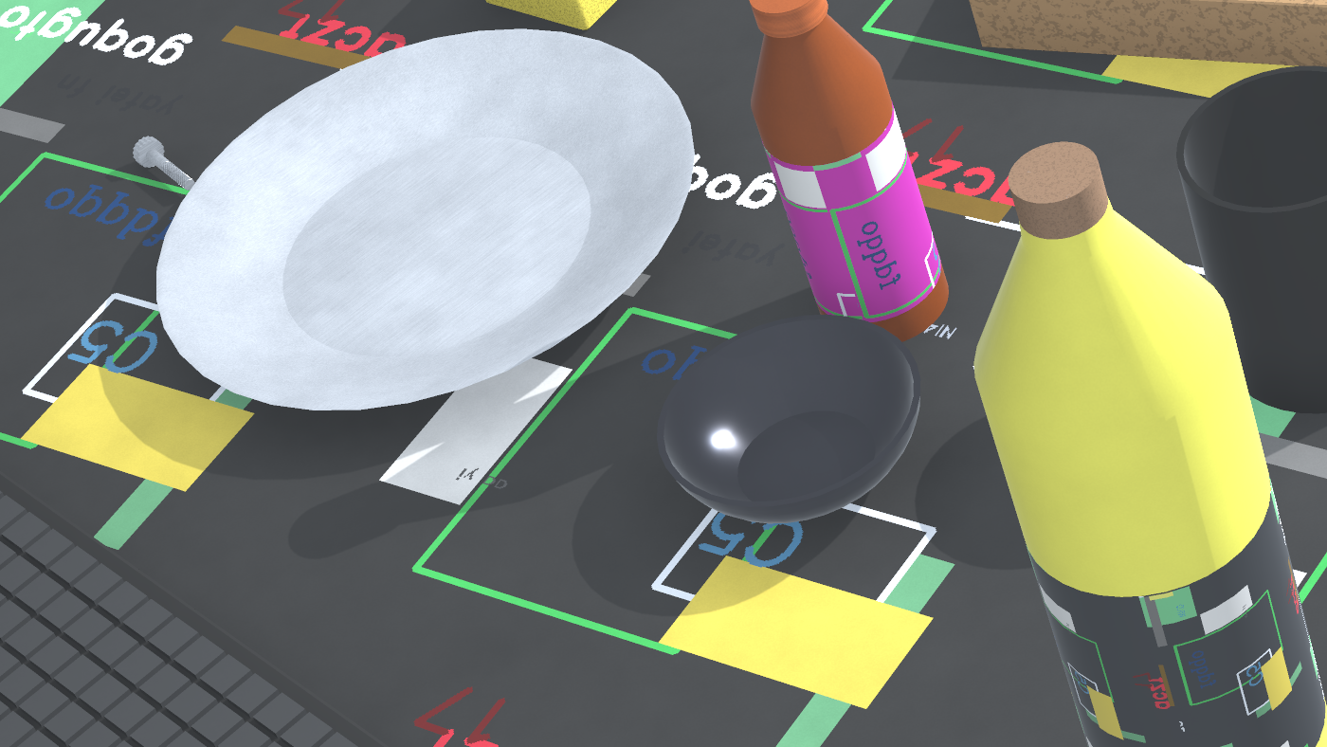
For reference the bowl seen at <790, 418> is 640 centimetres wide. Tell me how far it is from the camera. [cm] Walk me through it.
640 centimetres can't be right, so I'll go by the picture.
Actual size ≈ 11.1 cm
Endpoints: (668, 469), (918, 369)
Apparent size = √((918 - 668)² + (469 - 369)²) = 269 px
Focal length ≈ 4230 px
Depth = focal length × actual size / apparent size = 4230 × 11.1 / 269 = 174.5 cm
